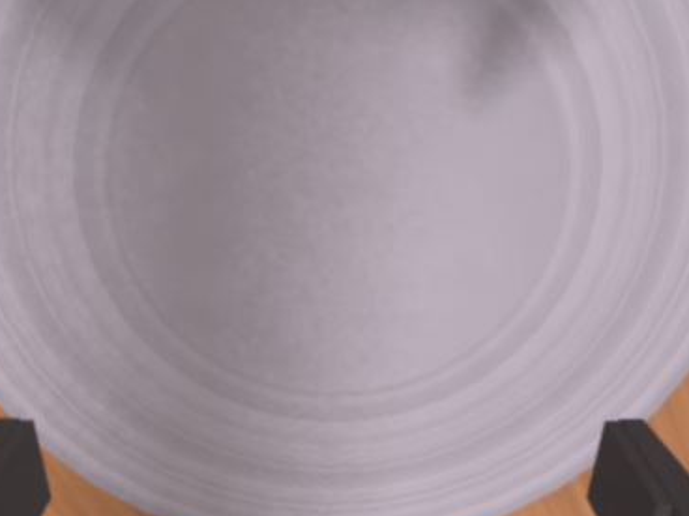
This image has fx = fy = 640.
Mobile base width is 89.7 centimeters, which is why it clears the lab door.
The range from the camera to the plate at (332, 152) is 19.7 centimeters.
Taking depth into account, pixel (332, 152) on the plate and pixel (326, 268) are 3.9 centimeters apart.
